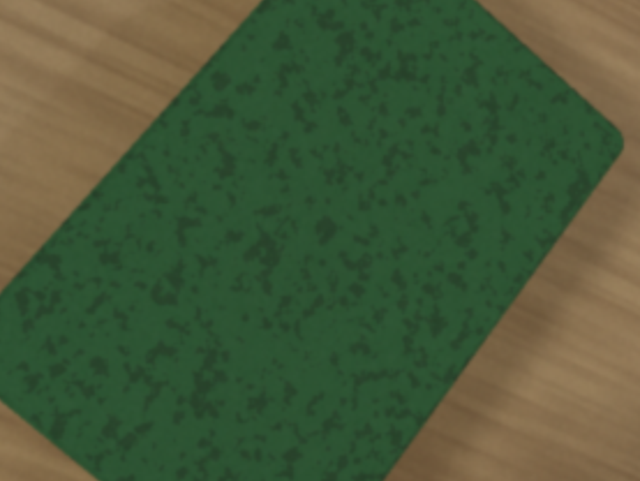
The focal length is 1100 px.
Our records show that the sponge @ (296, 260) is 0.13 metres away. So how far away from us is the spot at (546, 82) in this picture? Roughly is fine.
0.14 metres
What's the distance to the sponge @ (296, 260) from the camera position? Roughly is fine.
0.13 metres
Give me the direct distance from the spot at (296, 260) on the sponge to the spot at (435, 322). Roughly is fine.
0.02 metres
